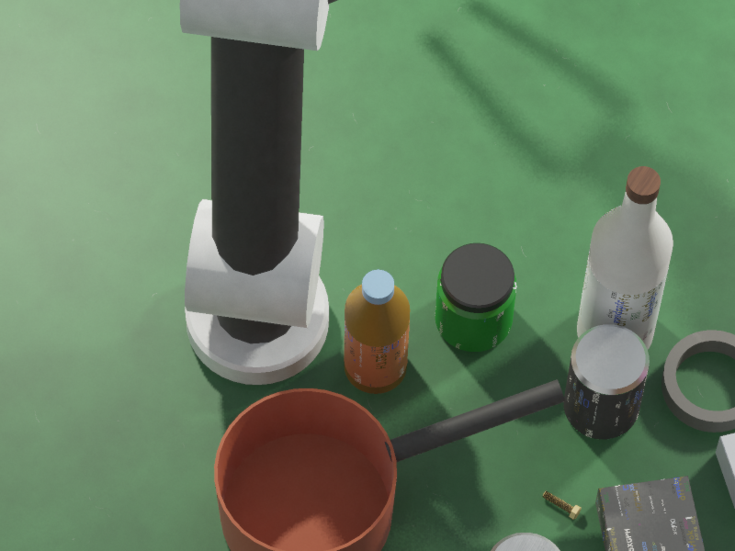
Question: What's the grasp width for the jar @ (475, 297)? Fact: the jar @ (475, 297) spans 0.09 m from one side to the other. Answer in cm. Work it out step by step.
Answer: True span = 9.0 cm (your figure)
There's nothing to calculate: the width is 9.0 cm.
